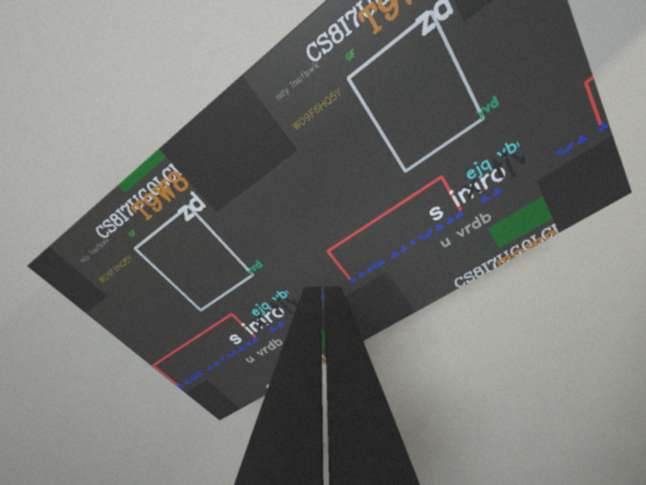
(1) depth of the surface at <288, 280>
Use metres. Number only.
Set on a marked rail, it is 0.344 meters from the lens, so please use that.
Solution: 0.344
